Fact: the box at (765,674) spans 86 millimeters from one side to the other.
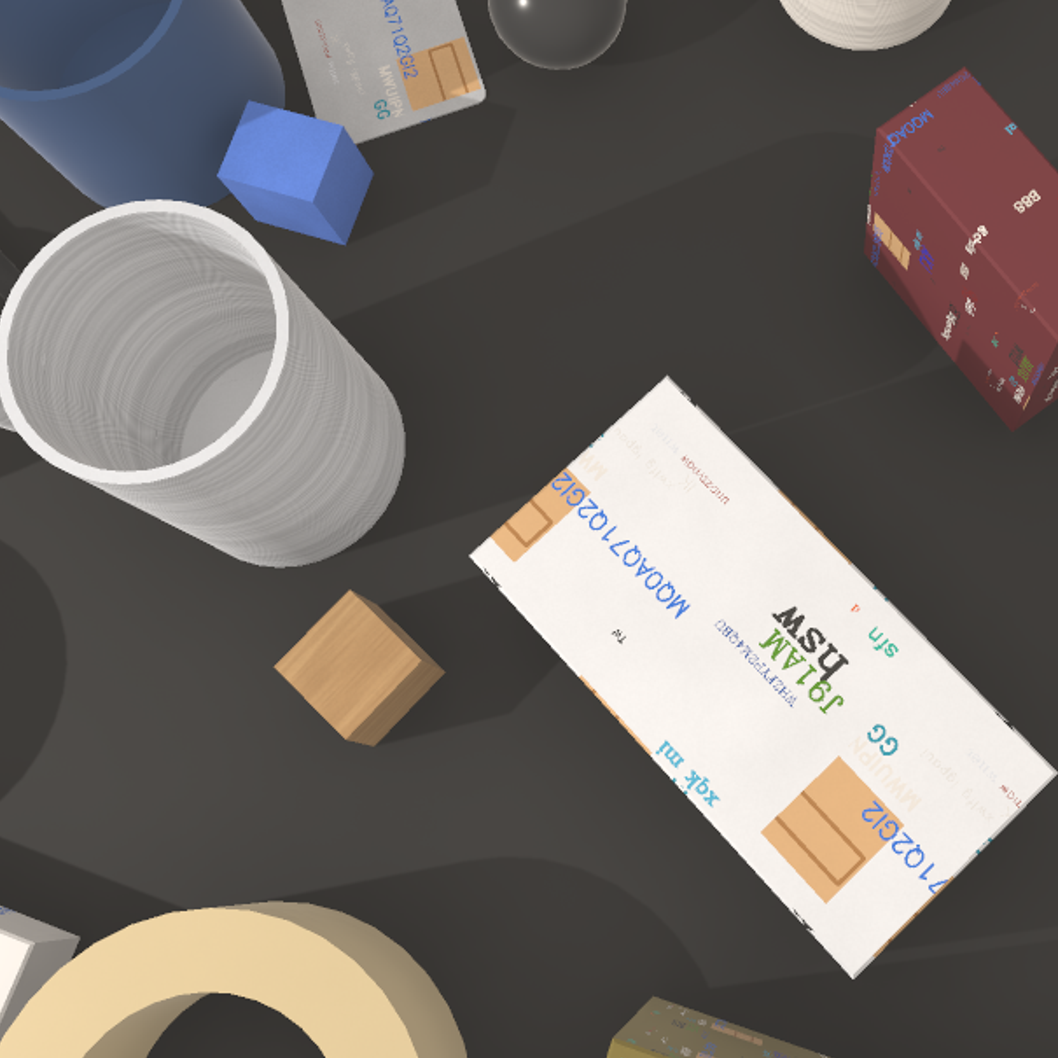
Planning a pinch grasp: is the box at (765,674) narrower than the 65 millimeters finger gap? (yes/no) No.
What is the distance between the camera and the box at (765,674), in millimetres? 478 millimeters.
